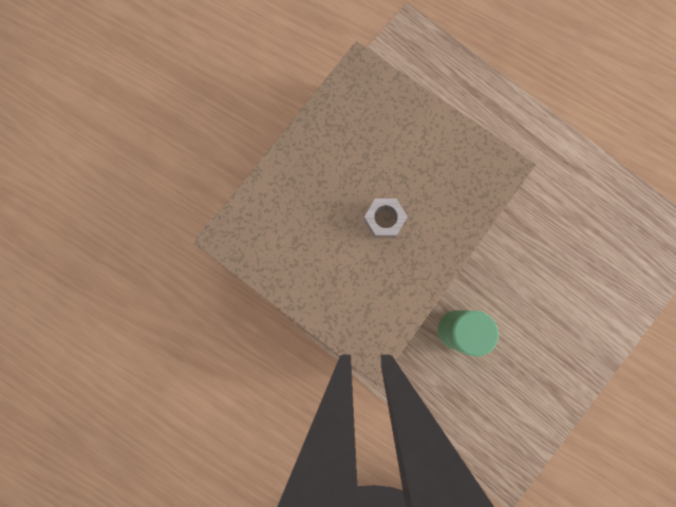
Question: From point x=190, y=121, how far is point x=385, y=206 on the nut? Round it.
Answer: approximately 22 centimeters

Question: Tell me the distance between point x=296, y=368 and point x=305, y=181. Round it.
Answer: approximately 16 centimeters

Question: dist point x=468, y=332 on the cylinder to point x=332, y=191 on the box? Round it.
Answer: approximately 15 centimeters

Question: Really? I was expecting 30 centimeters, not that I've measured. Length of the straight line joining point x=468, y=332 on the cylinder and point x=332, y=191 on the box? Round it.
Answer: approximately 15 centimeters

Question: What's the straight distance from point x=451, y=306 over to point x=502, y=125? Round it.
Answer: approximately 18 centimeters

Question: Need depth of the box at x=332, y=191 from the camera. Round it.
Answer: approximately 30 centimeters

